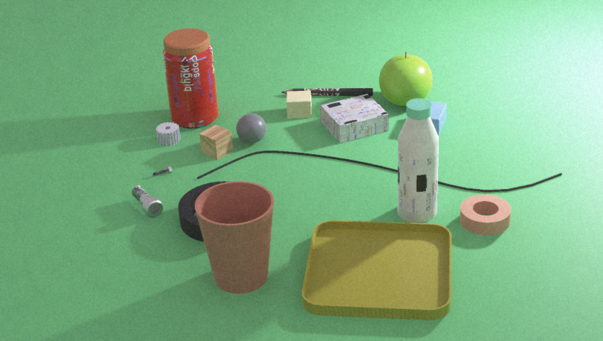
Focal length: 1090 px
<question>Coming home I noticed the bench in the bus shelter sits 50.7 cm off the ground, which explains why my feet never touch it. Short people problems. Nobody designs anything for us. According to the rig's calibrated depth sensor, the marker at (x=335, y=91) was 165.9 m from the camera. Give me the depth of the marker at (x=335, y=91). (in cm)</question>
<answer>About 165.9 cm, going by the photo. Is 165.9 m a typo?</answer>
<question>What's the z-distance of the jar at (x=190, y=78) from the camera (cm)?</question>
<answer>155 cm.</answer>
